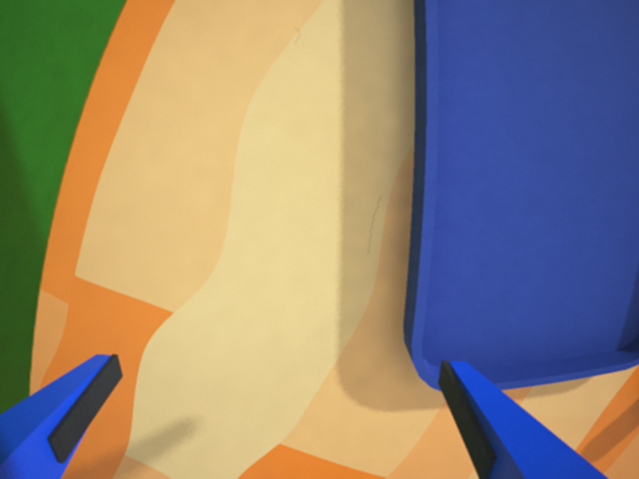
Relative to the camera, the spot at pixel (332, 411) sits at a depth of 6.5 in.
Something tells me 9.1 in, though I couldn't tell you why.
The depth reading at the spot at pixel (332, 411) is 6.5 in.
